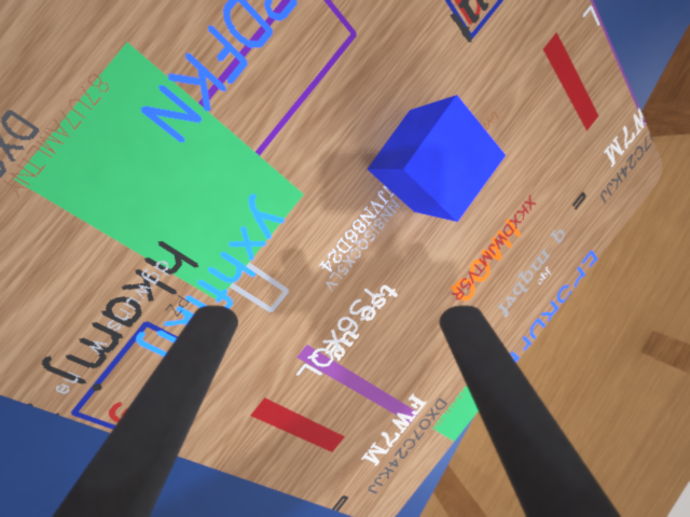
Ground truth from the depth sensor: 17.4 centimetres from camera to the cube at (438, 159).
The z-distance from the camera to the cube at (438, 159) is 17.4 centimetres.
